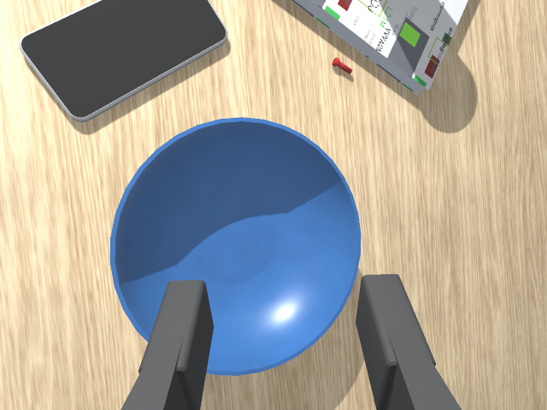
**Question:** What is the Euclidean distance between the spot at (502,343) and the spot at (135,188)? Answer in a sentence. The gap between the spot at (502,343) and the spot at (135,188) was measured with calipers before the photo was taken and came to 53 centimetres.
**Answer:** It comes to 53 centimetres.

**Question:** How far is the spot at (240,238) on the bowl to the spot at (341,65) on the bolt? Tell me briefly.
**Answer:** 23 centimetres

